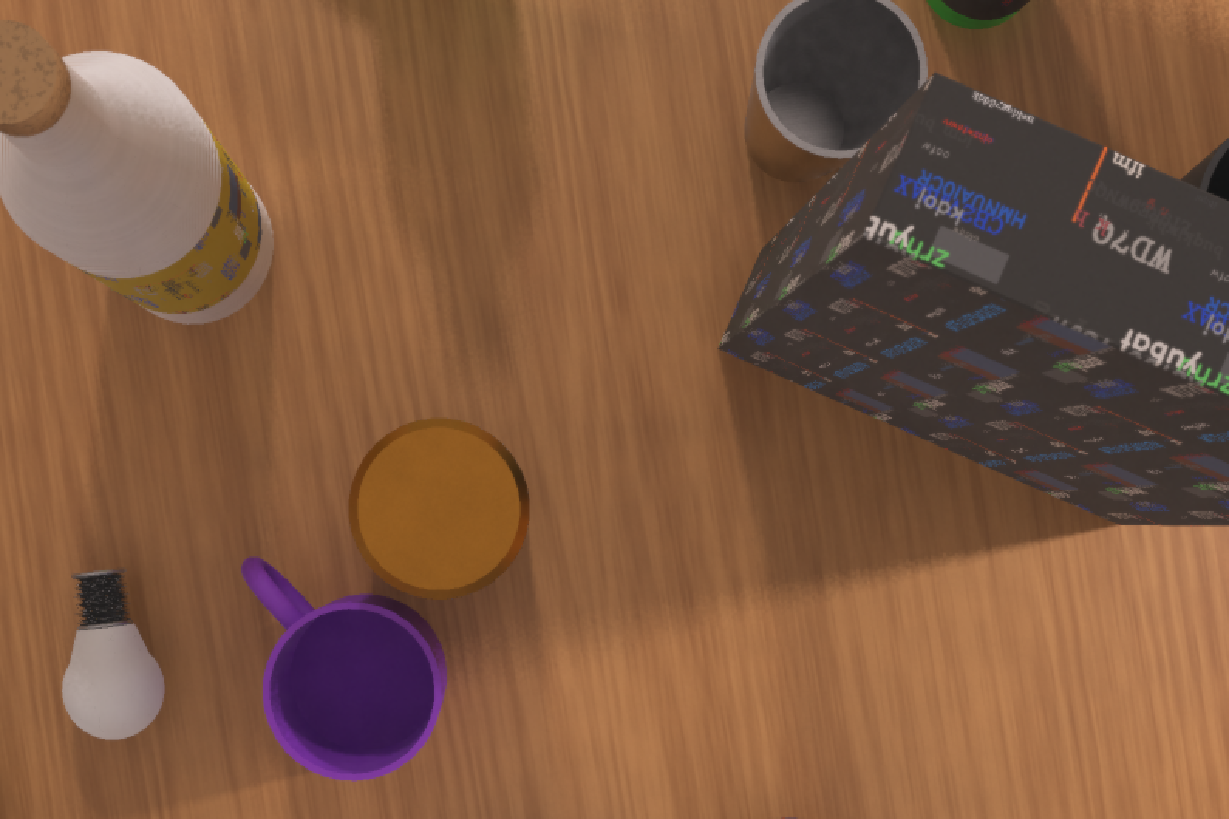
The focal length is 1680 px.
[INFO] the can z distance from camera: 68 cm
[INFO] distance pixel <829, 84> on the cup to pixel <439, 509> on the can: 28 cm
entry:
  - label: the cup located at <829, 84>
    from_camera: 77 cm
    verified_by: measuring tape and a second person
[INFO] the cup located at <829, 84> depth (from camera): 77 cm
